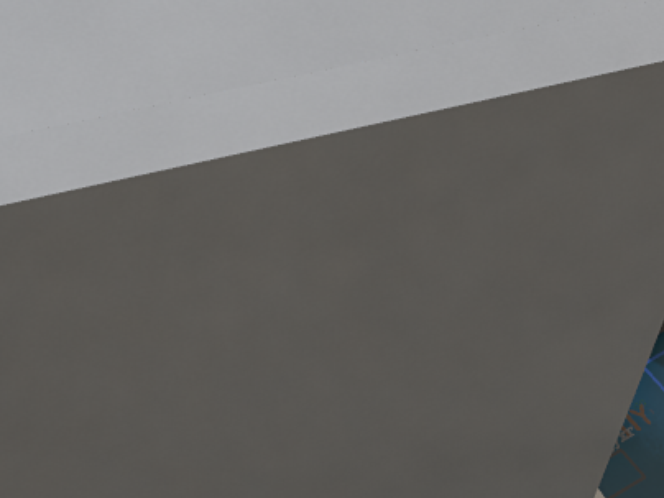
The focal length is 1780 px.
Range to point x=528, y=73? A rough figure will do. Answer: Roughly 32 cm.
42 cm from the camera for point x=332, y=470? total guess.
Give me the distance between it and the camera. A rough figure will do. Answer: 40 cm or so.
